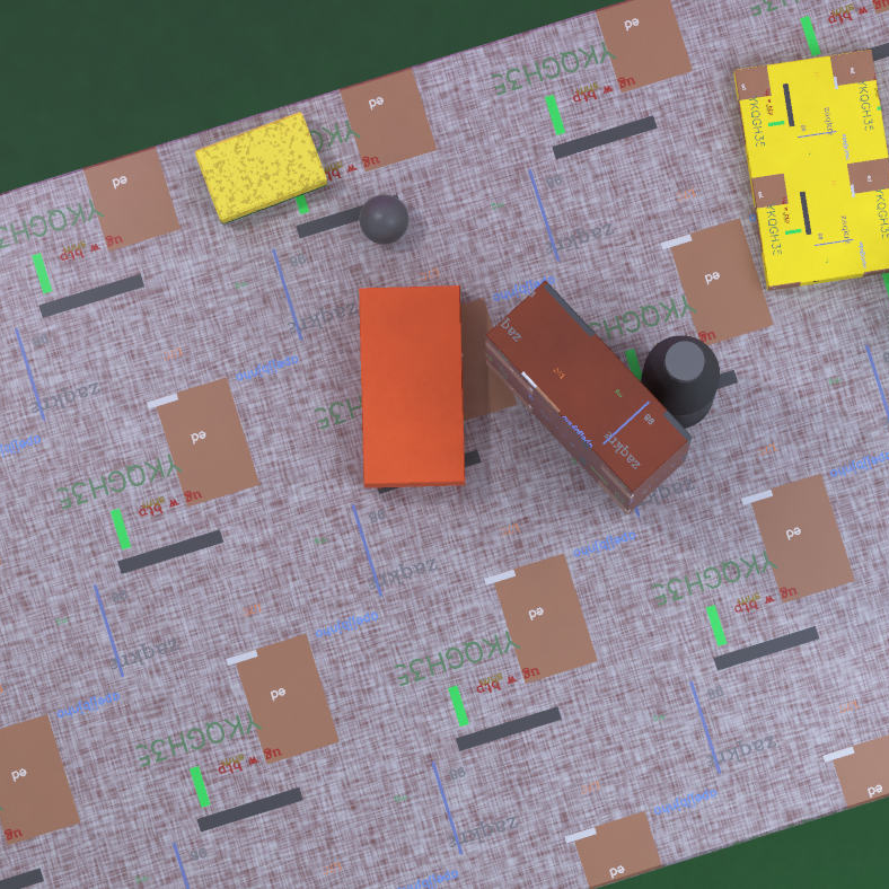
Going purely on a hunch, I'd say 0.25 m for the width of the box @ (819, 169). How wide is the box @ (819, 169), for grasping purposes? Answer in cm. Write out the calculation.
Depth ≈ 516.2 cm
Edge pixels: (750, 181), (888, 159)
Size in the image = √((888 − 750)² + (181 − 159)²) = 140 px
Focal length ≈ 6480 px
Physical size = depth × size in the image ÷ focal length = 516.2 × 140 ÷ 6480 = 11.2 cm
